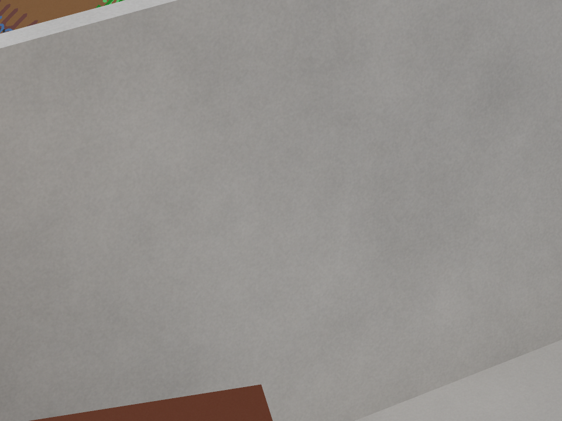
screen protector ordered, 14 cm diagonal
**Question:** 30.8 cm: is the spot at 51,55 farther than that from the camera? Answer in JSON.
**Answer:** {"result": true}

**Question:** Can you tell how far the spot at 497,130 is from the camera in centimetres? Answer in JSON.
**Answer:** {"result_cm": 45.1}

